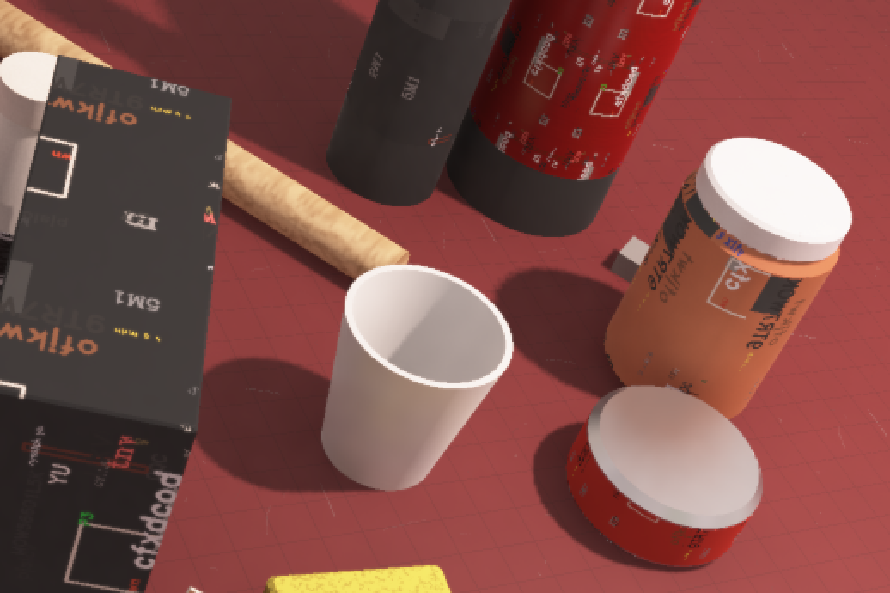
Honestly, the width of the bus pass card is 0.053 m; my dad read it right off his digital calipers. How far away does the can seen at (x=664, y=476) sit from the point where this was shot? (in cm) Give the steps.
Real span ≈ 8.2 cm
Edge pixels: (584, 423), (741, 528)
Apparent span = √((741 - 584)² + (528 - 423)²) = 189 px
Focal length ≈ 1680 px
Depth = focal length × real span / apparent span = 1680 × 8.2 / 189 = 72.9 cm
